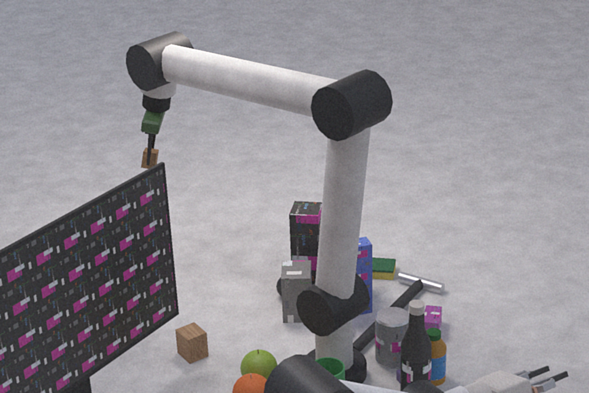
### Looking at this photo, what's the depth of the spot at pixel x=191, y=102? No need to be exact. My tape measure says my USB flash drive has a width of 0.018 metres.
It's about 3.7 metres away.

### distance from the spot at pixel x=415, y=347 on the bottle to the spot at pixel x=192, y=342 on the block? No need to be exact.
Around 0.5 metres, point to point.

